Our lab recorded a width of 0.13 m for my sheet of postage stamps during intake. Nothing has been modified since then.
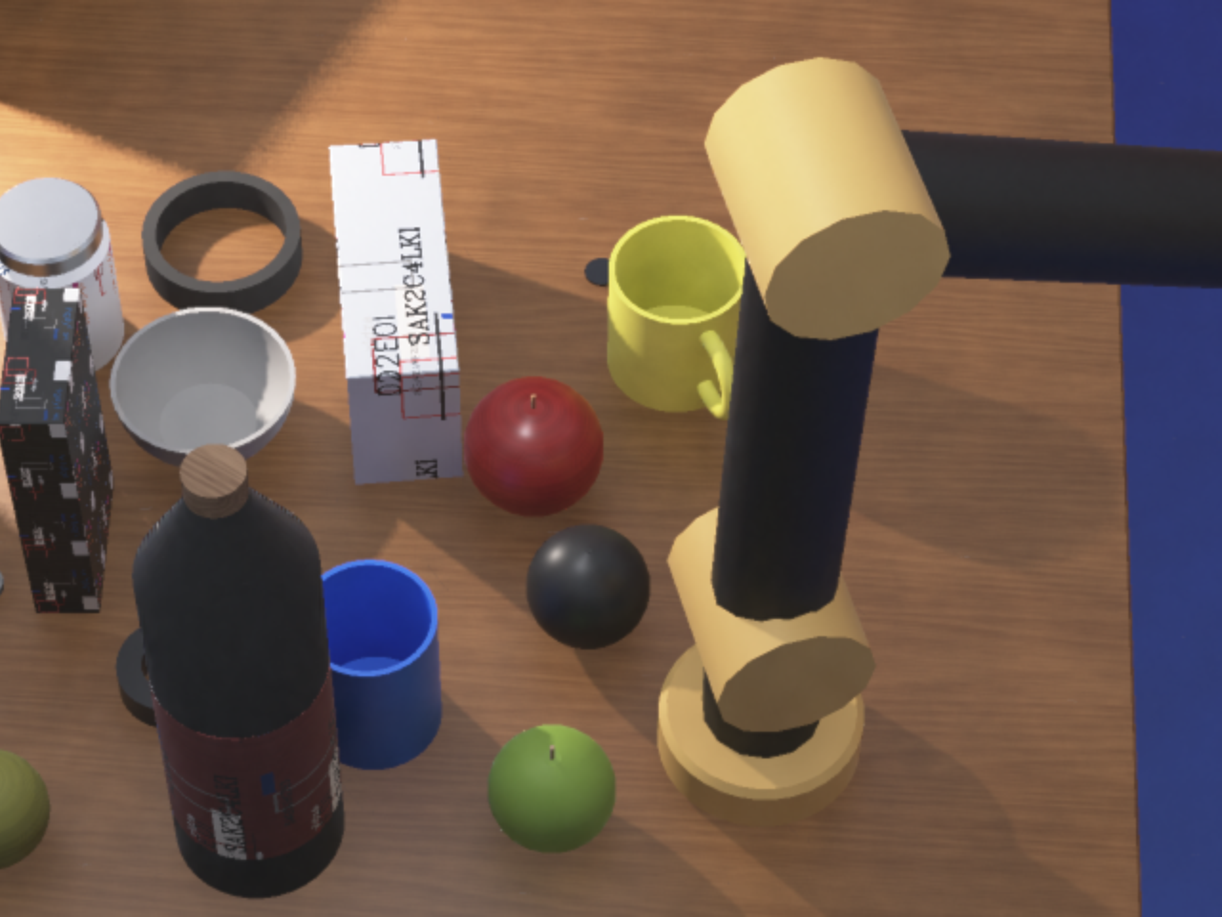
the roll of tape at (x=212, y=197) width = 0.1 m
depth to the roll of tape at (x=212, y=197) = 2 m
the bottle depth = 1.6 m
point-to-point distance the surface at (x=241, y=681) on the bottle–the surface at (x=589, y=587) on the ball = 0.3 m
